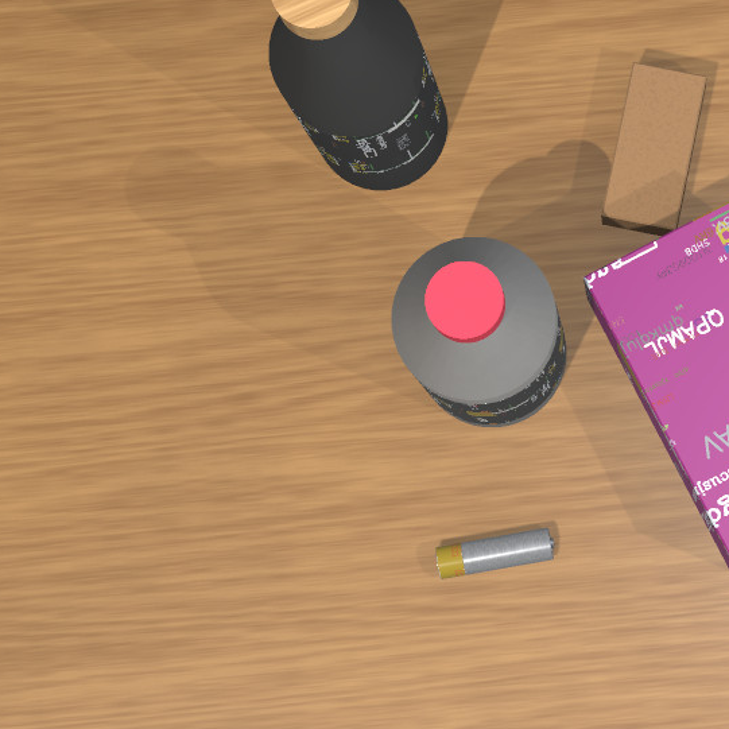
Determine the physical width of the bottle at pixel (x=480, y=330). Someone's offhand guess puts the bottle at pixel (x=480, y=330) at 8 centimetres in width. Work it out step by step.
Depth ≈ 99.2 cm
Endpoints: (401, 359), (556, 307)
Apparent size = √((556 - 401)² + (359 - 307)²) = 163 px
Focal length ≈ 2490 px
Real size = depth · apparent size / focal length = 99.2 · 163 / 2490 = 6.5 cm
